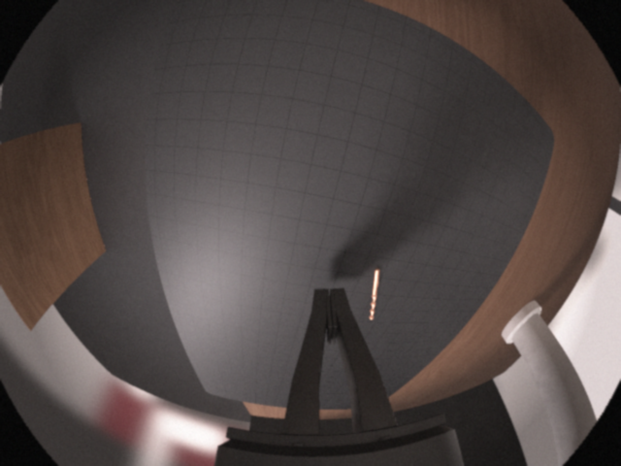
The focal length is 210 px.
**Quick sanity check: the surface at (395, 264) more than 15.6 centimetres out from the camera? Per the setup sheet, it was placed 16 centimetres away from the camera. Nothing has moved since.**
yep

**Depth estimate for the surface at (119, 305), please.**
132.4 centimetres

